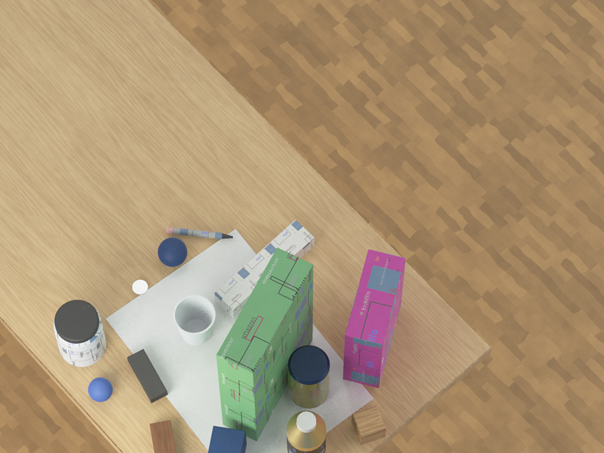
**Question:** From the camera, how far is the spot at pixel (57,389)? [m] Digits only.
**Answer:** 4.46

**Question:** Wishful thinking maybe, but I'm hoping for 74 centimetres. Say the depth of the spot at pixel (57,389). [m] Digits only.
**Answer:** 4.46

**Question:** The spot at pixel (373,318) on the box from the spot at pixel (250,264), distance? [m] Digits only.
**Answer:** 0.3

